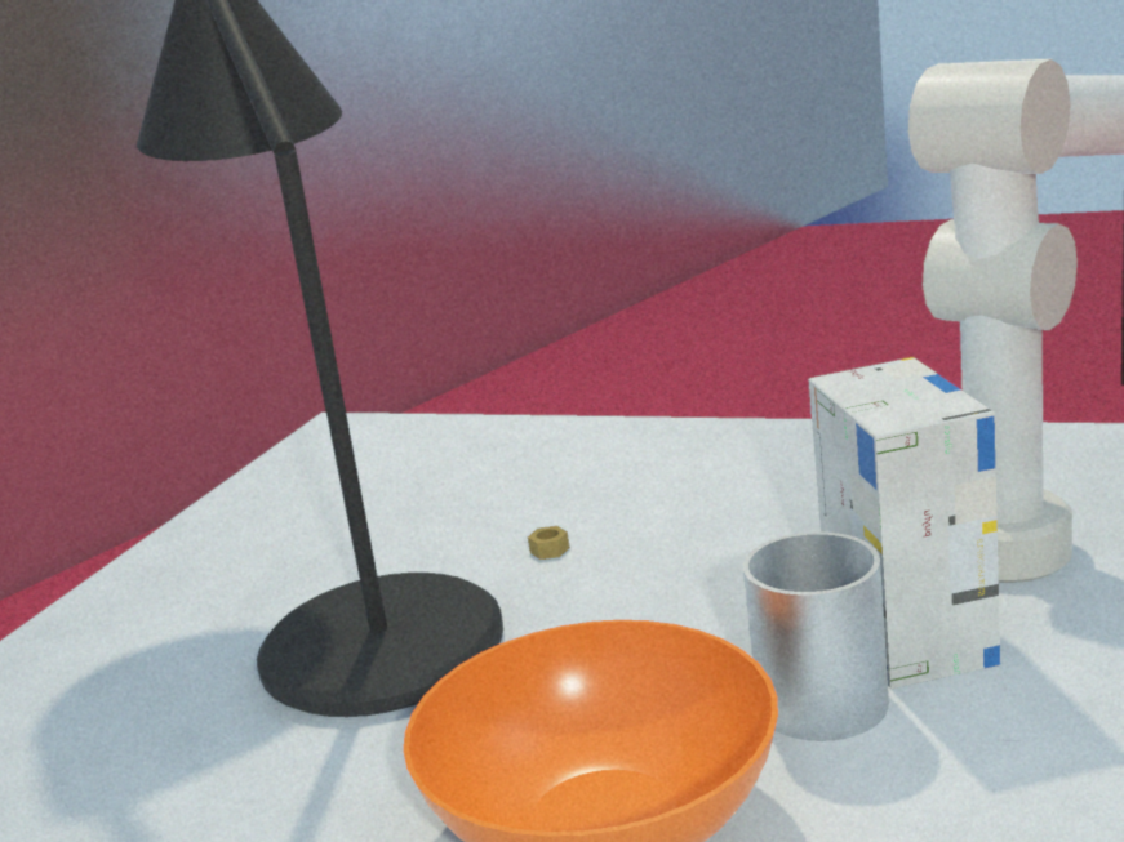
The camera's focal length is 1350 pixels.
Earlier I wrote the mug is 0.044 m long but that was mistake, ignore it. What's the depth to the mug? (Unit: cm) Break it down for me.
Actual size ~ 11.3 cm
Opposite edges: (809, 532), (822, 741)
Size in pixels = sqrt((822 - 809)**2 + (741 - 532)**2) = 209 px
Distance from the camera = focal length * actual size / size in pixels = 1350 * 11.3 / 209 = 73.0 cm
